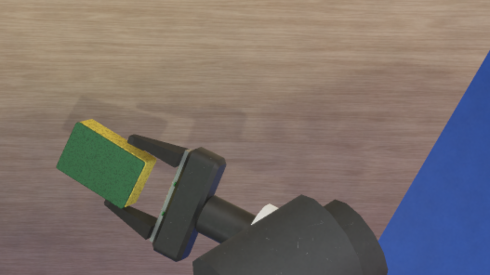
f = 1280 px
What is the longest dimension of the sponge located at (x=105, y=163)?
9 cm
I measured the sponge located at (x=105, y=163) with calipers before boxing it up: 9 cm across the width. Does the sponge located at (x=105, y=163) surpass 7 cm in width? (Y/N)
Y
